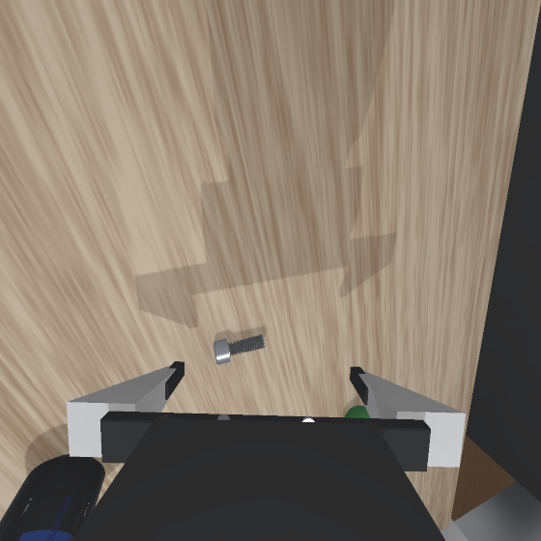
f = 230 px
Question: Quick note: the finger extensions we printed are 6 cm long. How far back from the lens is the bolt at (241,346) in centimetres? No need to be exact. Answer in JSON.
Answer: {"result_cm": 19}

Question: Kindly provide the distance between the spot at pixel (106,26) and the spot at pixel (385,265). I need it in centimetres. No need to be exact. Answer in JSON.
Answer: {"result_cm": 25}

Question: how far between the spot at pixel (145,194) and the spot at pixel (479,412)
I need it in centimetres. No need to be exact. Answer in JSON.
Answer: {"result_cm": 84}

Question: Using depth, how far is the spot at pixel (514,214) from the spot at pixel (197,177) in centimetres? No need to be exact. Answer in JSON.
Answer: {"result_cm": 54}

